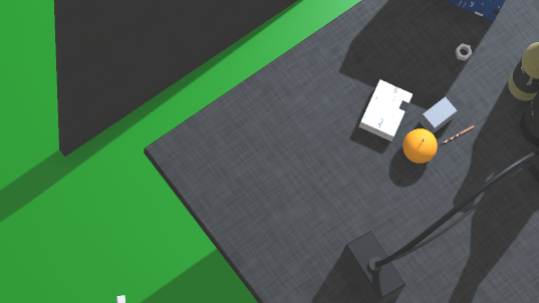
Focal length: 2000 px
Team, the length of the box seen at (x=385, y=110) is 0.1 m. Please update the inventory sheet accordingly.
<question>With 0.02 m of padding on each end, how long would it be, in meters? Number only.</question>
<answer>0.14</answer>
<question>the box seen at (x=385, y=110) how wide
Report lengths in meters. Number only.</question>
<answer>0.07</answer>
